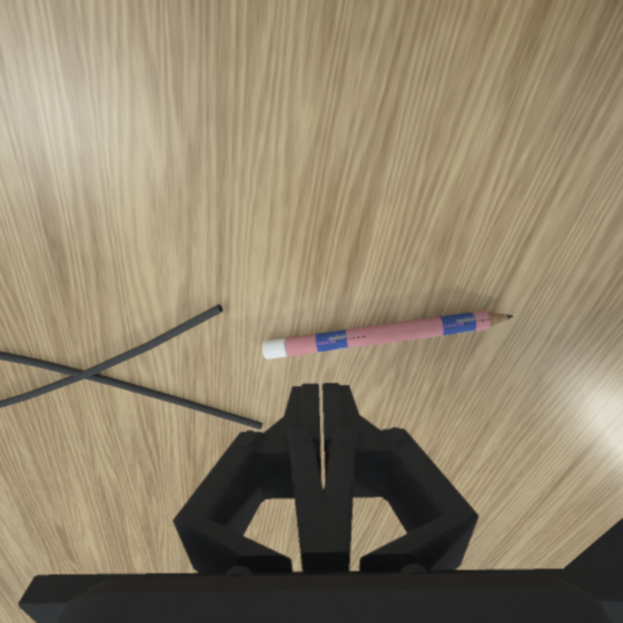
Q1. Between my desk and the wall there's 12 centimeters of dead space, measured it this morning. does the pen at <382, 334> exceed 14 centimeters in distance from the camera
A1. yes

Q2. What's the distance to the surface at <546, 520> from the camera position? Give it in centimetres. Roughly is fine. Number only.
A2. 27

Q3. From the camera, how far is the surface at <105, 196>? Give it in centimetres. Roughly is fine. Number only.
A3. 15

